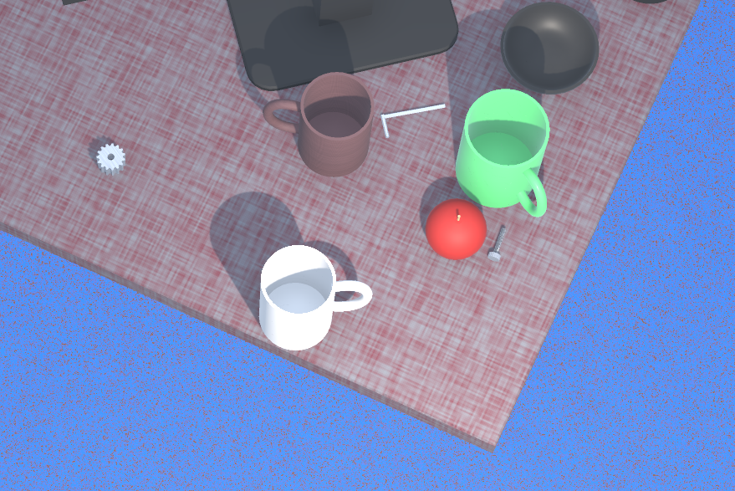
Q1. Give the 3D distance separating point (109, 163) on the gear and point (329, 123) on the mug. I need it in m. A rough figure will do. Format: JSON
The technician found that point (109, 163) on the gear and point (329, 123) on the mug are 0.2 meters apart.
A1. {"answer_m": 0.2}

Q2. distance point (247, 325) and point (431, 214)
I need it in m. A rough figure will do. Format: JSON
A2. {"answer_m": 0.2}

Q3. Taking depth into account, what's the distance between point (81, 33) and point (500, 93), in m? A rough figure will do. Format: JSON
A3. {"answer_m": 0.4}

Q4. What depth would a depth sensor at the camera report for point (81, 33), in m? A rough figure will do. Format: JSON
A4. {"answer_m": 2.6}

